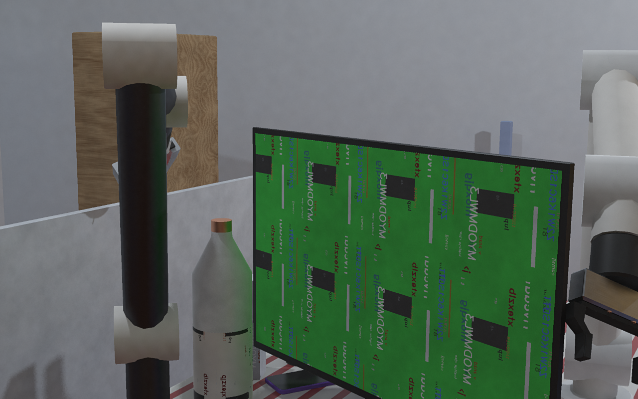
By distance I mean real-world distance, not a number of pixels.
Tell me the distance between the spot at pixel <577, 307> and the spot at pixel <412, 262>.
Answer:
approx 23.1 centimeters
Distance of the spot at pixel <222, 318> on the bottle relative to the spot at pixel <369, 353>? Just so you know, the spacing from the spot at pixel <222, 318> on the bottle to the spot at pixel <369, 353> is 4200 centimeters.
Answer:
About 21.6 centimeters, going by the photo. Is 4200 centimeters a typo?
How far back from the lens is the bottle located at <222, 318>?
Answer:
Approximately 118.3 centimeters.
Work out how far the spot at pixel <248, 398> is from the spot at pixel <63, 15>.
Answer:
306.7 centimeters
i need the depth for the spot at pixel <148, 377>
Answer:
I'd say 115.5 centimeters.
